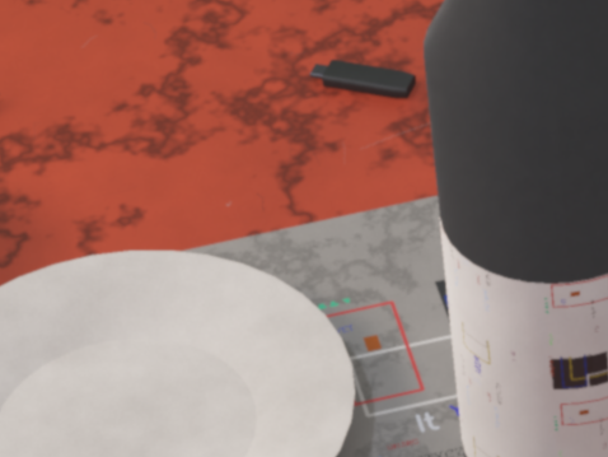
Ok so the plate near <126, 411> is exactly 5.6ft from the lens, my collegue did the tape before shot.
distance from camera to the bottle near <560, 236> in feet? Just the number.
4.9
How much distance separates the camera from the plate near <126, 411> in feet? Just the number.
5.6
